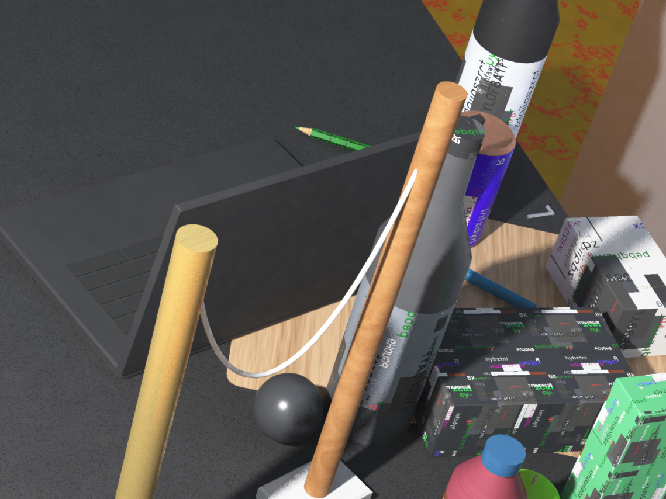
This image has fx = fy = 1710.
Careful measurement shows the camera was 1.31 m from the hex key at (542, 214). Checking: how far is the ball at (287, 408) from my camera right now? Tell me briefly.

Seen from the camera, the ball at (287, 408) lies at a depth of 1.04 m.

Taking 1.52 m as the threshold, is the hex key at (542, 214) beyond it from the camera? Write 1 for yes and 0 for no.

0

